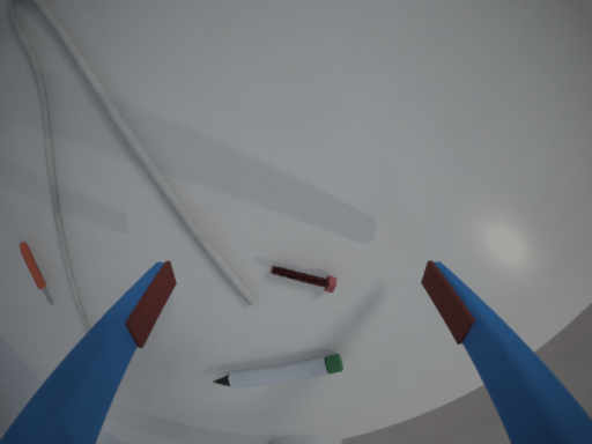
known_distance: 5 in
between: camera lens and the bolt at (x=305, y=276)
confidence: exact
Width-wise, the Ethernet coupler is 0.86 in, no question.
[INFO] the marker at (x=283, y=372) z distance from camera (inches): 6
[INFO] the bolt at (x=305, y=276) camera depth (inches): 5
